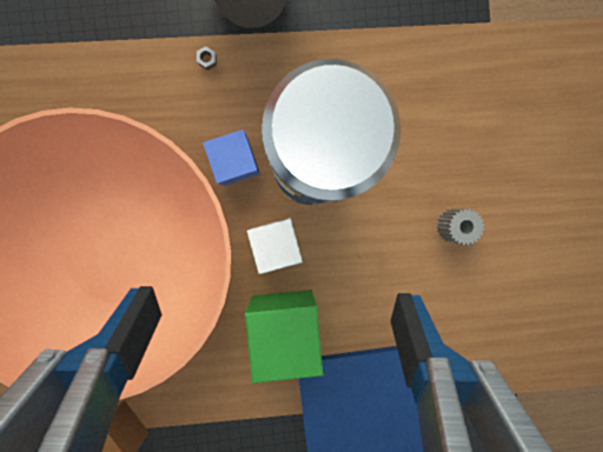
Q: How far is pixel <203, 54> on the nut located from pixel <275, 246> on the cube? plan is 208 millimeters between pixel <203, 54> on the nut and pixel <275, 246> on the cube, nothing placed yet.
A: It's about 152 millimeters.
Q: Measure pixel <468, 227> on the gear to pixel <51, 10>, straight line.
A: Straight line: 347 millimeters.
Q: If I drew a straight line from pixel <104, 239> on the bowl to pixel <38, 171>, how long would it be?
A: It's about 61 millimeters.
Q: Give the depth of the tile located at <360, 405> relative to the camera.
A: Its depth is about 259 millimeters.
